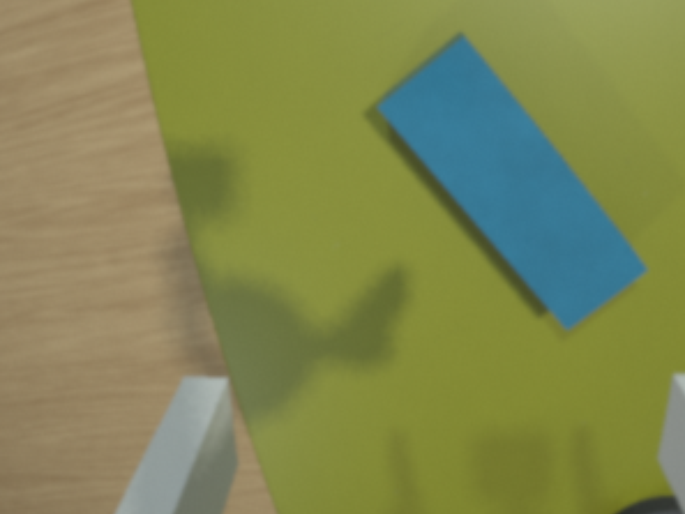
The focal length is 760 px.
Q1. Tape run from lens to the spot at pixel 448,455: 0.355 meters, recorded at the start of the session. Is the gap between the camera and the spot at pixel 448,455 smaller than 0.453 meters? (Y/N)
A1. Y

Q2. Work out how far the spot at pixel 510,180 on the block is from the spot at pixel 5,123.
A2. 0.831 meters

